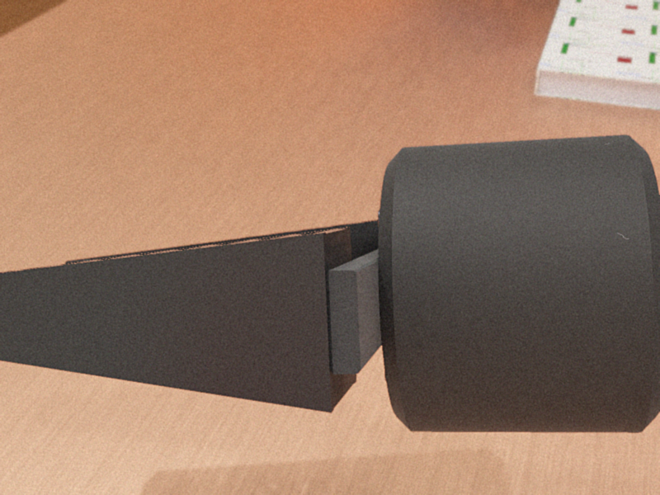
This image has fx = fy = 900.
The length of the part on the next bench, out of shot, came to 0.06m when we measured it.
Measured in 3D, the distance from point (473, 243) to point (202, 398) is 0.19m.
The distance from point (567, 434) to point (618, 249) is 0.16m.
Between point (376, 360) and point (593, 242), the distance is 0.19m.
